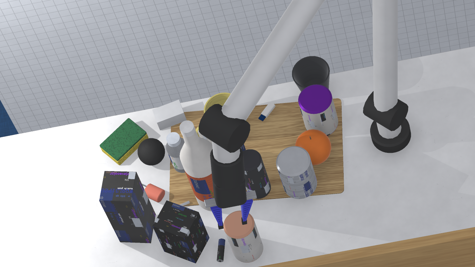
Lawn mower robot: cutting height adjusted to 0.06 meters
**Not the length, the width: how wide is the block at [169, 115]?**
0.06 meters

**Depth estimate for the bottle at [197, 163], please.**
4.01 meters

